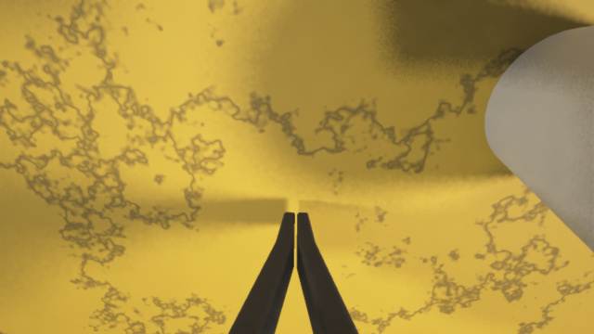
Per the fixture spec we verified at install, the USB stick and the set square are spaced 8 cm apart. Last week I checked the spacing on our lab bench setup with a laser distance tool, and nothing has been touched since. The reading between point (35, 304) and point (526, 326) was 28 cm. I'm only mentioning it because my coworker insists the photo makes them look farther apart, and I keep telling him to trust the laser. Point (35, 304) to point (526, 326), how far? 28 cm.
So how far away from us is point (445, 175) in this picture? 13.8 cm.
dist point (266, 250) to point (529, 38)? 14.2 cm.
